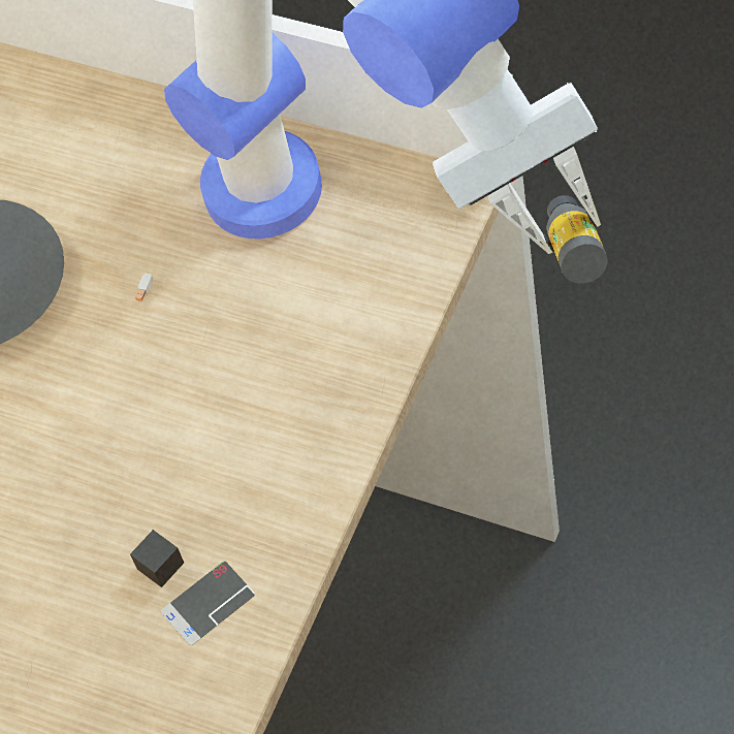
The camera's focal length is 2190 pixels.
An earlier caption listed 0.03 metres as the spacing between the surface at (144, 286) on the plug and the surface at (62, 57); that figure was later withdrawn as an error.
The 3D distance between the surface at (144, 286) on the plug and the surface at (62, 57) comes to 0.37 metres.
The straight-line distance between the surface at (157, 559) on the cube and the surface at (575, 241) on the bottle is 0.58 metres.
